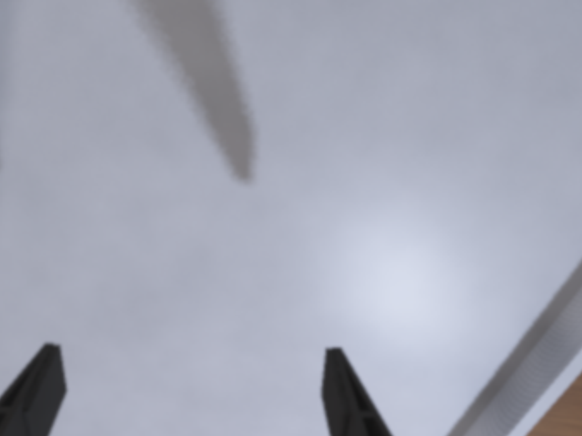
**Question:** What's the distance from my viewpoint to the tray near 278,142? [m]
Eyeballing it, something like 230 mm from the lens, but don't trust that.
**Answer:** about 0.177 metres

